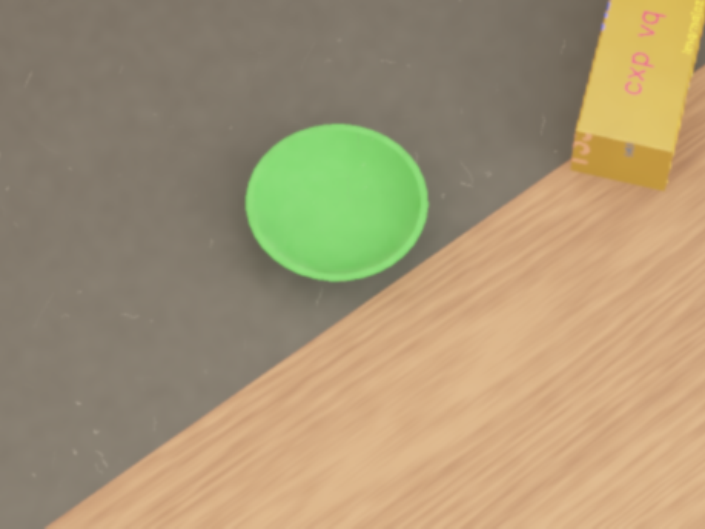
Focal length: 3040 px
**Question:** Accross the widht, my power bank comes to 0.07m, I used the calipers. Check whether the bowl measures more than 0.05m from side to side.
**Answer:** yes

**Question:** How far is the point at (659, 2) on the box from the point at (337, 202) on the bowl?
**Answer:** 0.18m

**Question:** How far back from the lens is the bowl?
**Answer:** 1.39m

